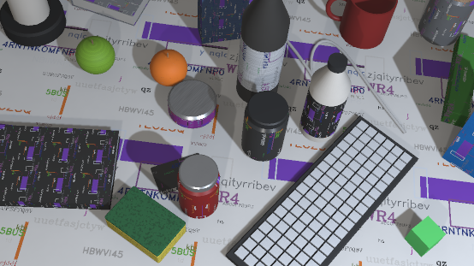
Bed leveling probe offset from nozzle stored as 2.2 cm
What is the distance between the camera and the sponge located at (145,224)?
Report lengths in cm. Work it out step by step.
Actual span ≈ 7.4 cm
Edge pixels: (131, 243), (159, 204)
Span in the image = √((159 - 131)² + (243 - 204)²) = 48 px
Focal length ≈ 620 px
Distance from the camera = focal length × actual span / span in the image = 620 × 7.4 / 48 = 95.6 cm
